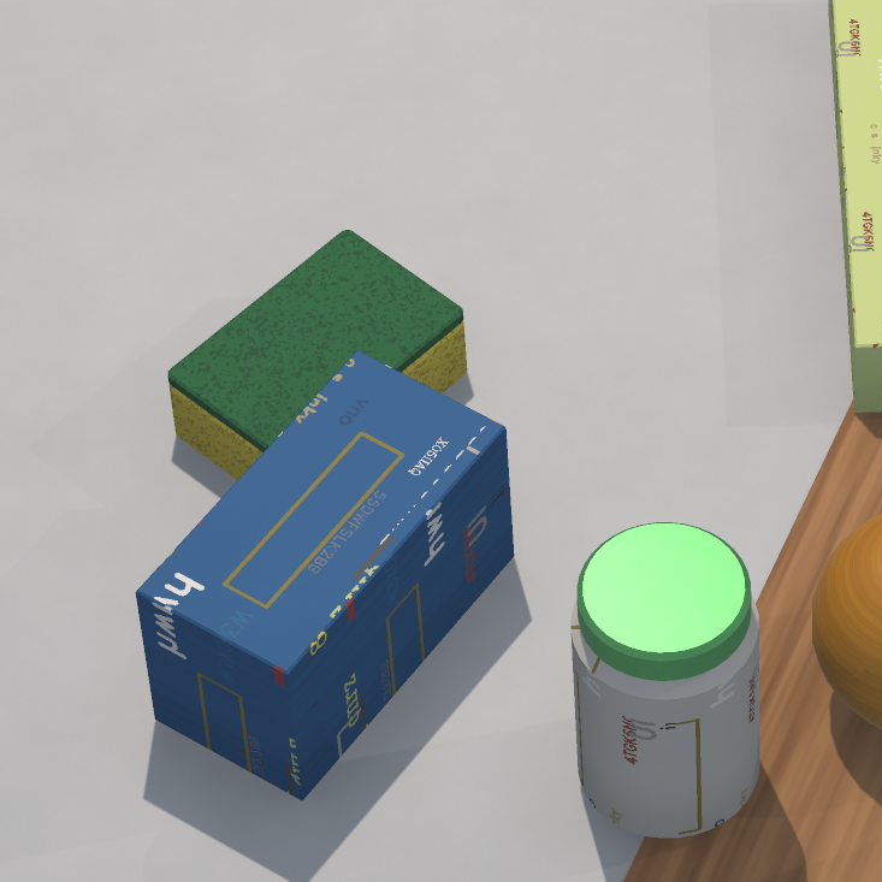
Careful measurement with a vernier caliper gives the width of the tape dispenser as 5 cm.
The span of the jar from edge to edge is 6 cm.
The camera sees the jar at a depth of 178 cm.
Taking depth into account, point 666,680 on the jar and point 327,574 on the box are 13 cm apart.
